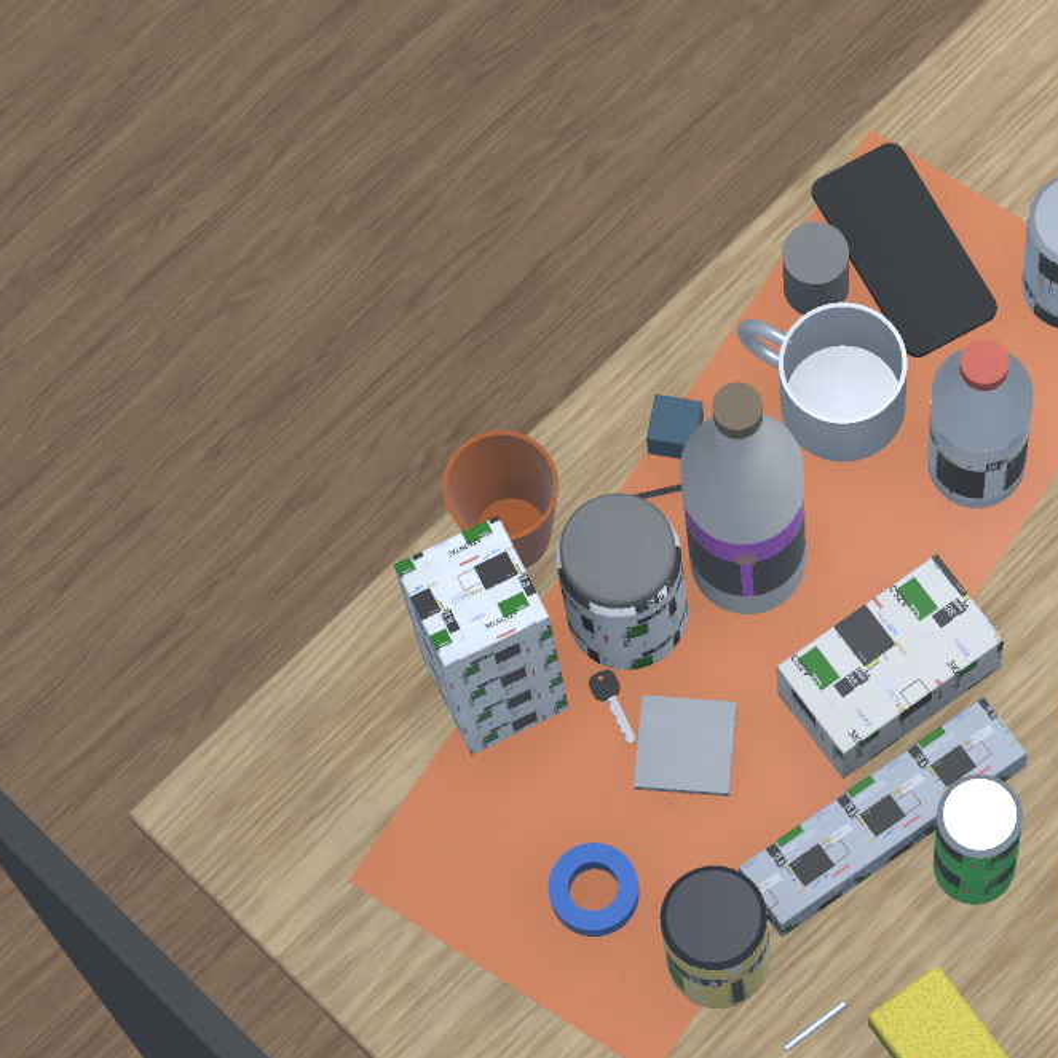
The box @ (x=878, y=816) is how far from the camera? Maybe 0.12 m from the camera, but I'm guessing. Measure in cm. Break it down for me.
Real size: about 19.0 cm
Edge pixels: (765, 898), (1007, 729)
Size in pixels = sqrt((1007 - 765)^2 + (898 - 729)^2) = 295 px
Focal length: about 4630 px
Depth = focal length * real size / size in pixels = 4630 * 19.0 / 295 = 298.2 cm
